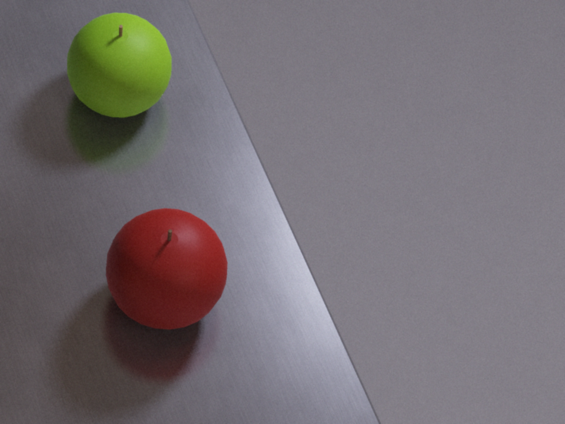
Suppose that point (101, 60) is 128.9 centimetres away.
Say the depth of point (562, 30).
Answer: Point (562, 30) sits 246.2 centimetres from the camera.
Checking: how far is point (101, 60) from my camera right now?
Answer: Point (101, 60) has a depth from the camera of 128.9 centimetres.
